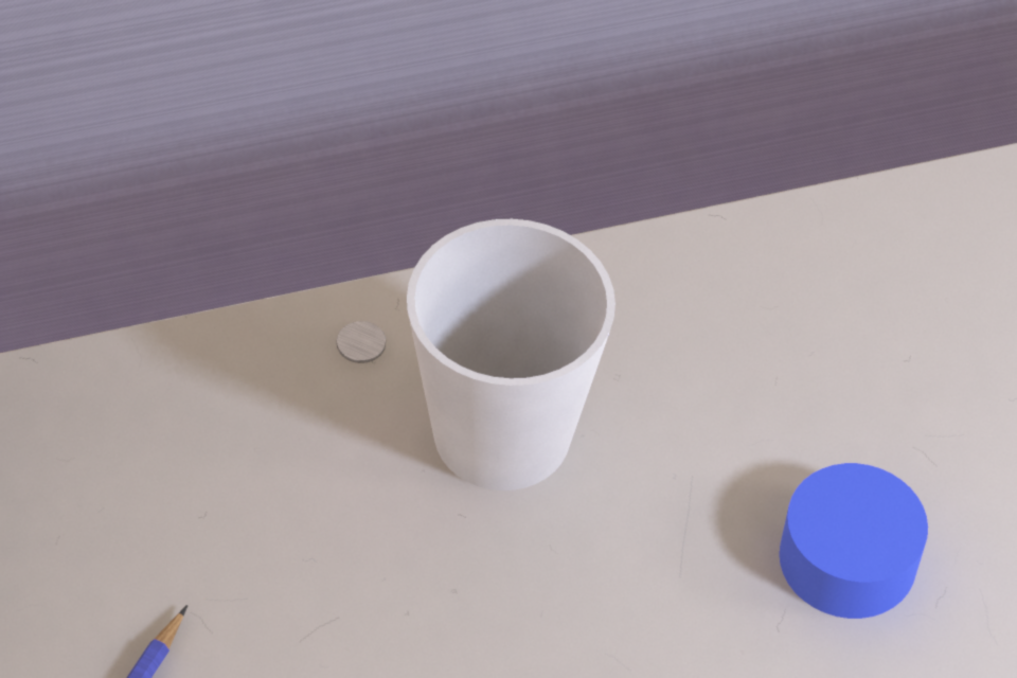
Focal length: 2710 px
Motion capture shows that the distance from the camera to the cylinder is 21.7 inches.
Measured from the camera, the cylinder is 21.7 inches away.
